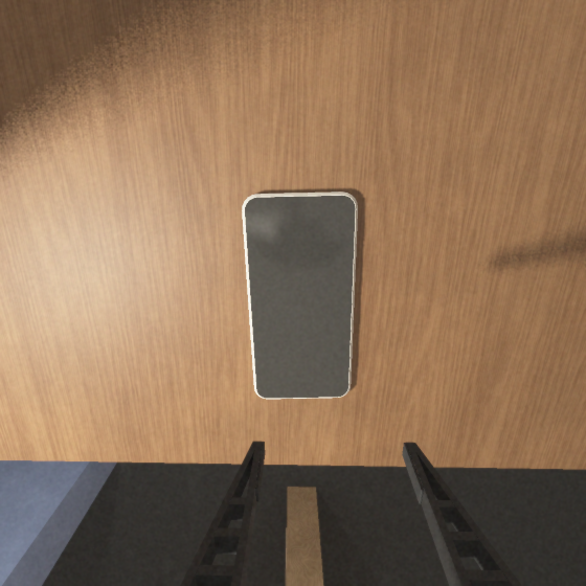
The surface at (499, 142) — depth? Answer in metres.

Close to 0.207 metres.

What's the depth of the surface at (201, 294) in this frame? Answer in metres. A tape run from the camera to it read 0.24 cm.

That 0.24 cm doesn't fit this picture. I'd estimate 0.239 metres.

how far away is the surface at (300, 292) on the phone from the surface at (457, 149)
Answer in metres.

About 0.133 metres.

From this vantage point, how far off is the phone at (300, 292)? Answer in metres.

Roughly 0.23 metres from the viewpoint.

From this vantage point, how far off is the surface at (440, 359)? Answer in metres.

It's 0.257 metres away.

